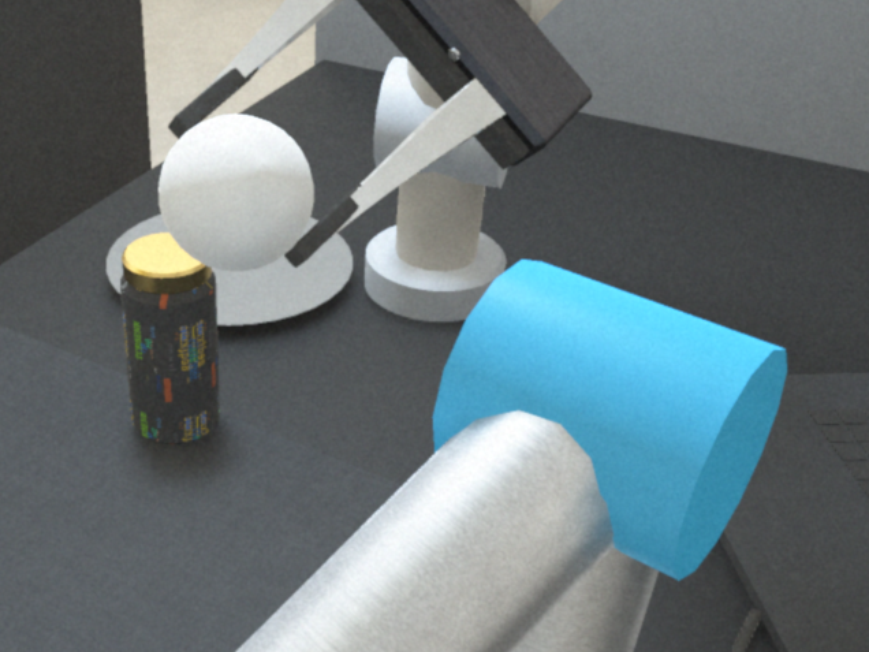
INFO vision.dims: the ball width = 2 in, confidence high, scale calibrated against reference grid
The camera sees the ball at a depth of 14.8 in.
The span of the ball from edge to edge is 2 in.
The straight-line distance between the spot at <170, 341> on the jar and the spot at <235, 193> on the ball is 12.1 in.
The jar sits 26.6 in from the camera.
